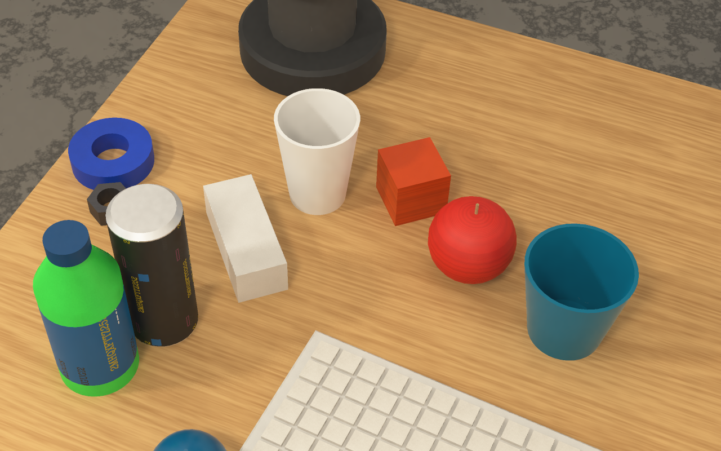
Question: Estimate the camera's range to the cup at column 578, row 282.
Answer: 0.896 m

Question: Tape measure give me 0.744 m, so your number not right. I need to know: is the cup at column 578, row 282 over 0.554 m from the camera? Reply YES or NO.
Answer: YES

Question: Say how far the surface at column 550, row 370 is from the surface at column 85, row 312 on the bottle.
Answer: 0.29 m

